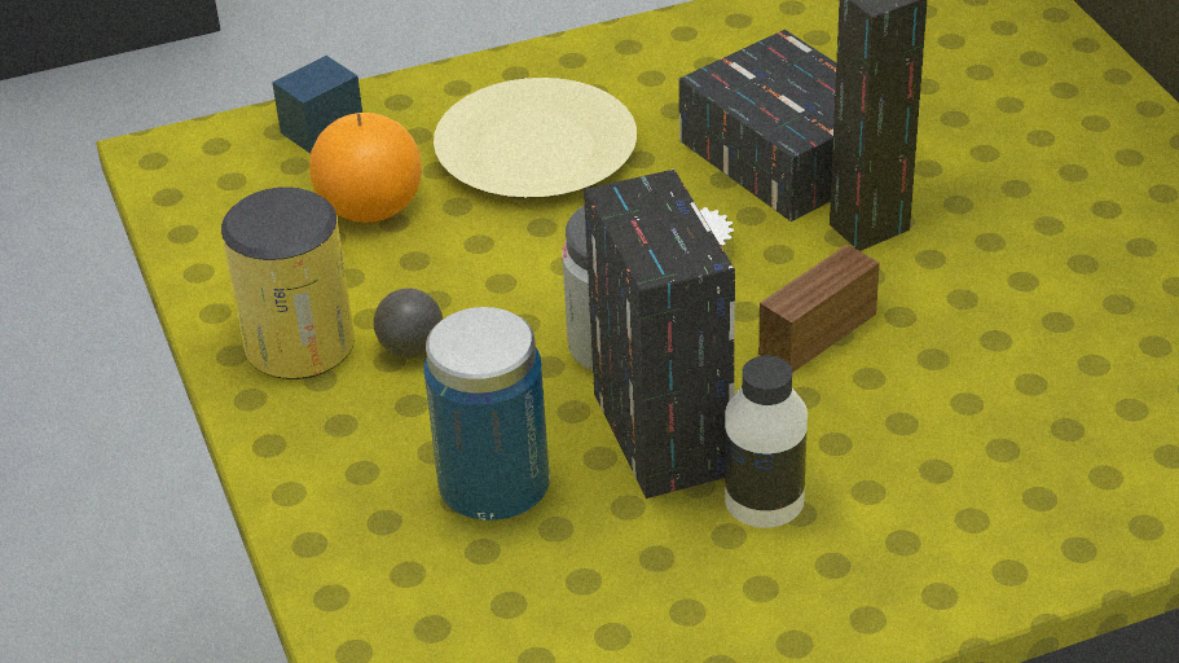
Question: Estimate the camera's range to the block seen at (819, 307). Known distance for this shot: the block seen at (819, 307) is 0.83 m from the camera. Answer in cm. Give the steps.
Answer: Depth = 83.0 cm, as given
Answer: 83.0 cm
